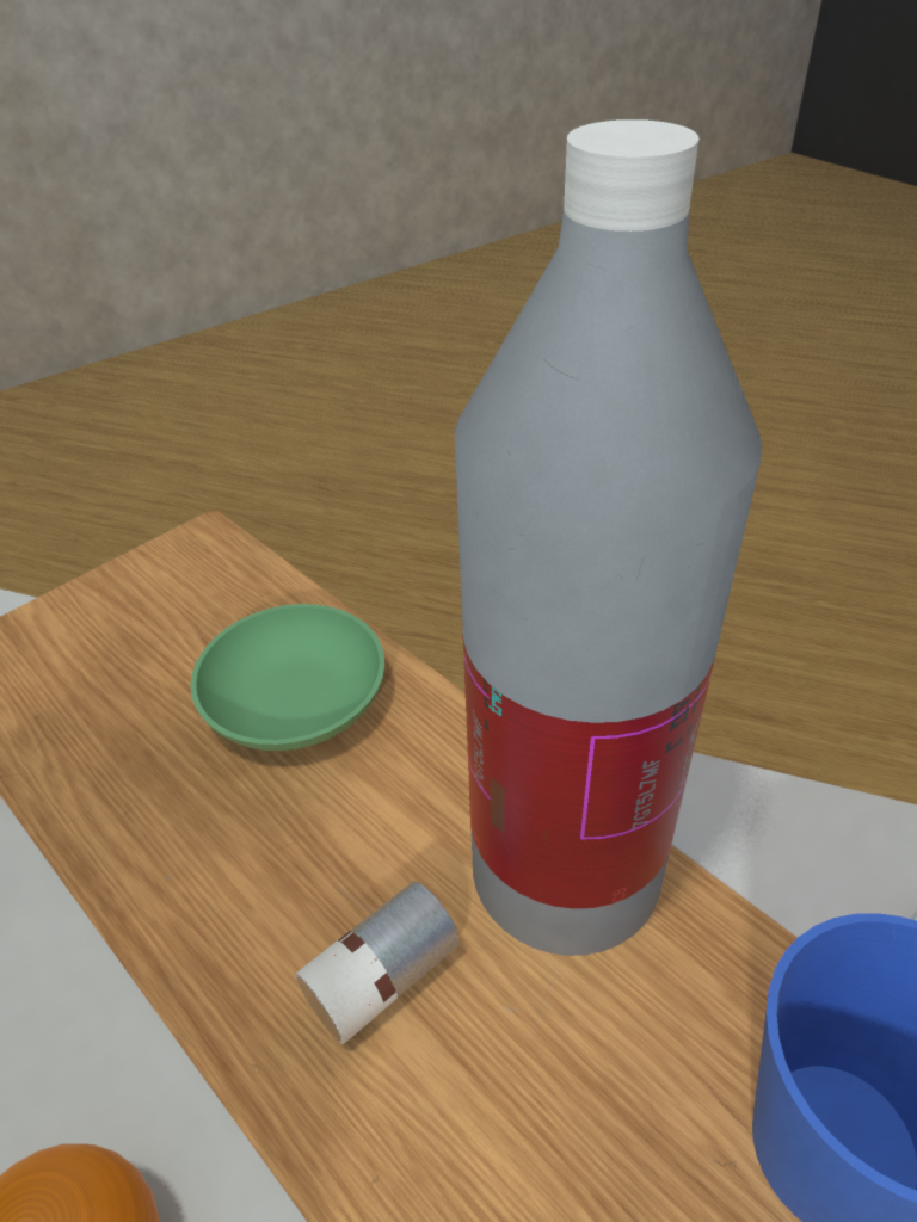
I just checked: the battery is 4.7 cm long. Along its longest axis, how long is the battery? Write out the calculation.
Actual size = 4.7 cm (your figure)
There's nothing to calculate: the length is 4.7 cm.
